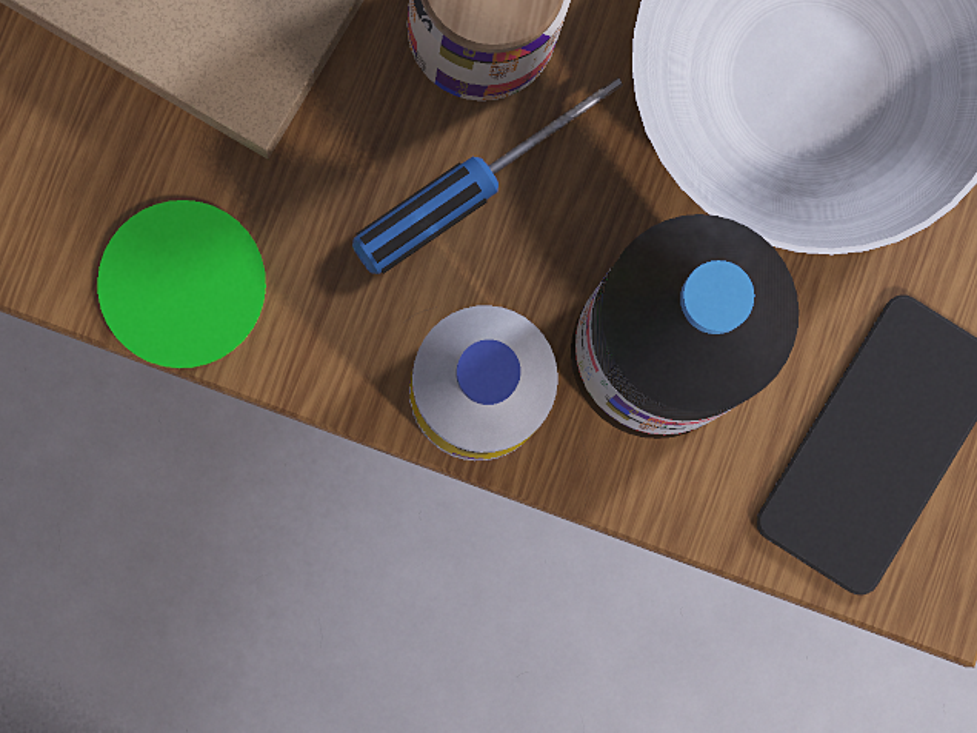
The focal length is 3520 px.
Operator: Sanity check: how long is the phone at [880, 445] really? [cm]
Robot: Somewhere around 14 cm.
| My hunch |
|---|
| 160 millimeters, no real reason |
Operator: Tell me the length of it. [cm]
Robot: Somewhere around 14 cm.
